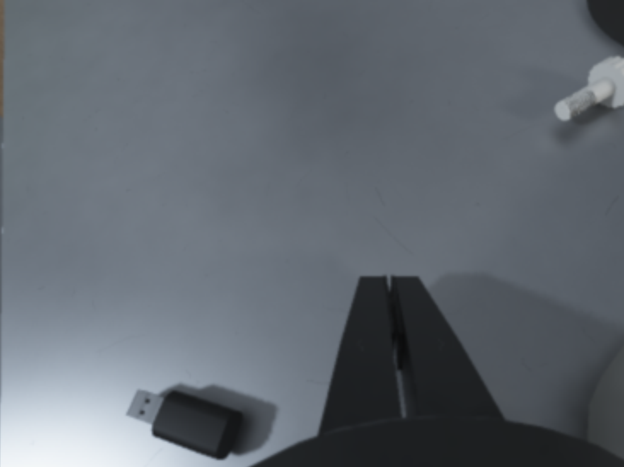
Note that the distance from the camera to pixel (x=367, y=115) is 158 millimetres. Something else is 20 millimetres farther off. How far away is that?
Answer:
178 millimetres.
